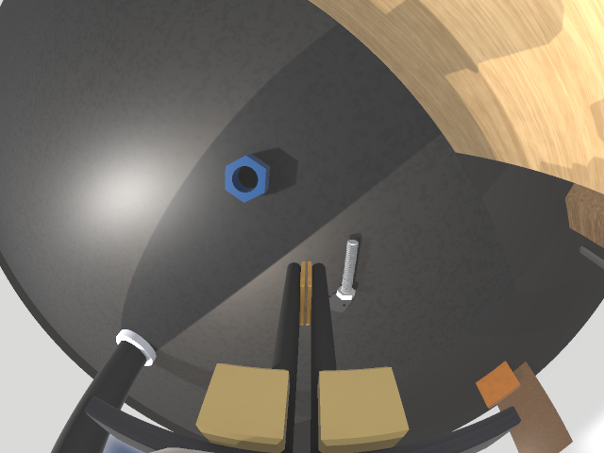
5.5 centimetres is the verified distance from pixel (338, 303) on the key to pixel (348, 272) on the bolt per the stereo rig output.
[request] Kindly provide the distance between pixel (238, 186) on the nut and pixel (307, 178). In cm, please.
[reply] 6.7 centimetres
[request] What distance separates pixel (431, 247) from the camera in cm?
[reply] 24.8 centimetres
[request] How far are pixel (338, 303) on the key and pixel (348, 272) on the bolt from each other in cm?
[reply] 5.5 centimetres
